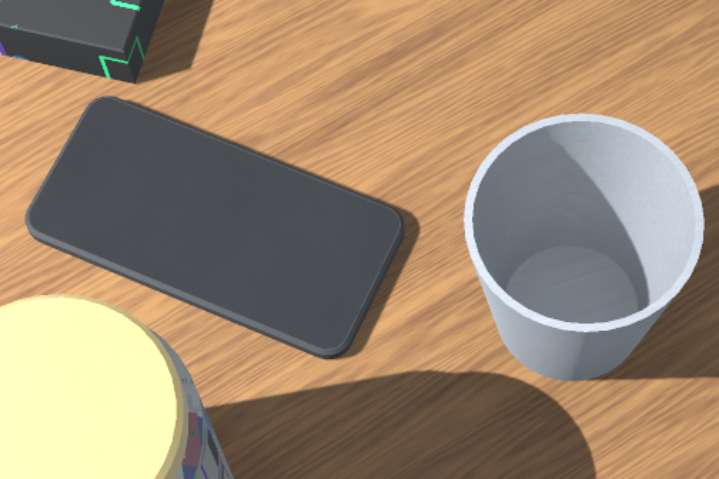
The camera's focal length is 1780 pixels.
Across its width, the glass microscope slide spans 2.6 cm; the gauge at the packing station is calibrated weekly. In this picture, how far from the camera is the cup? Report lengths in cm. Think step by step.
Real size: about 8.4 cm
Opposite edges: (481, 165), (664, 309)
Size in pixels = sqrt((664 - 481)^2 + (309 - 165)^2) = 233 px
Distance from the camera = focal length * real size / size in pixels = 1780 * 8.4 / 233 = 64.2 cm
